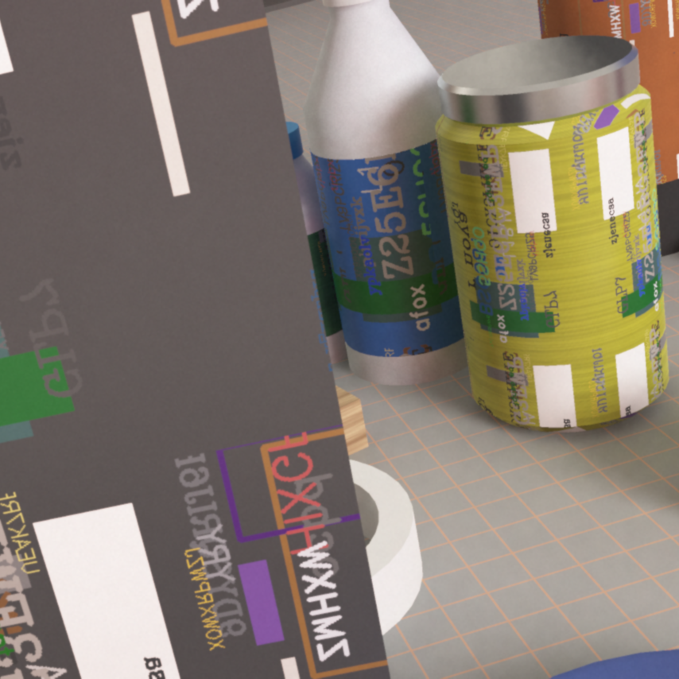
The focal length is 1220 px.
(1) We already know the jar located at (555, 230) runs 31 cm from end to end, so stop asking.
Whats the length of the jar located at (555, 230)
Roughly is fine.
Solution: 31 cm.
